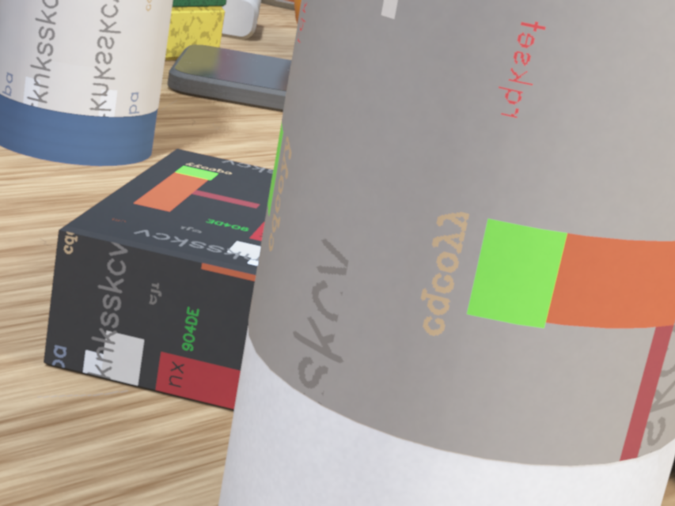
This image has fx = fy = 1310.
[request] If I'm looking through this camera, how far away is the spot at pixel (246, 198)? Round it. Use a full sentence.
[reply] The camera sees the spot at pixel (246, 198) at a depth of 28 cm.
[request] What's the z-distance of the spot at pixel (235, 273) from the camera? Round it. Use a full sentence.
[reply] The camera sees the spot at pixel (235, 273) at a depth of 23 cm.
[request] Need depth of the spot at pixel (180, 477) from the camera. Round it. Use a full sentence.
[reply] The scene depth at the spot at pixel (180, 477) is 22 cm.
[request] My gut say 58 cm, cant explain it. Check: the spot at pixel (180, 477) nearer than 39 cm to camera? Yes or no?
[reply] yes
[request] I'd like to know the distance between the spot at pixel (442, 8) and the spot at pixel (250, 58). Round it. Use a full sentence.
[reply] Going straight from the spot at pixel (442, 8) to the spot at pixel (250, 58) covers 40 cm.
